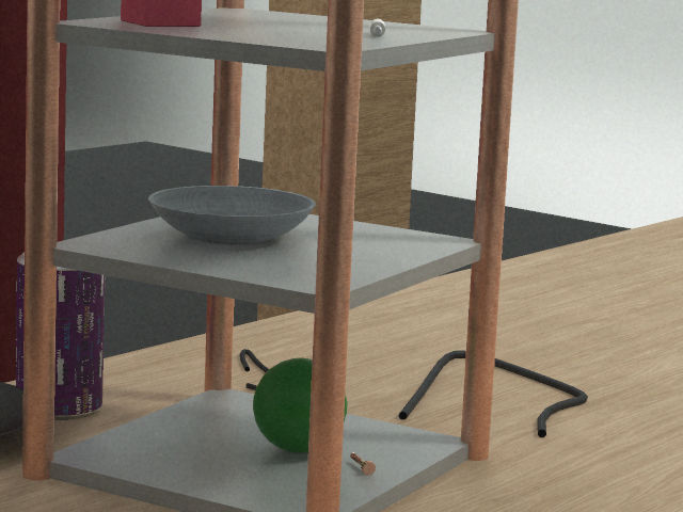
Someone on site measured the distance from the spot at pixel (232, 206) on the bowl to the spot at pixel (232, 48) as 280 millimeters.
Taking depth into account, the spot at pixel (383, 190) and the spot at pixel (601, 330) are 3513 millimeters apart.
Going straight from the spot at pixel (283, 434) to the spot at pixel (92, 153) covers 7784 millimeters.
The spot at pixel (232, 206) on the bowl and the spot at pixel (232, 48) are 280 millimeters apart.
